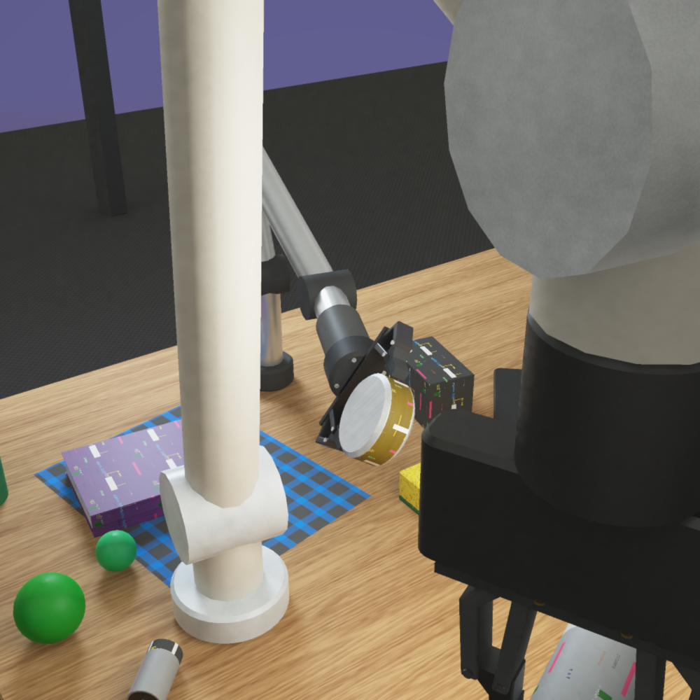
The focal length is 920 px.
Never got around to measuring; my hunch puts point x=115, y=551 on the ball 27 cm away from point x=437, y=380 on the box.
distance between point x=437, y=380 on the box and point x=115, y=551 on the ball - 45.4 cm.
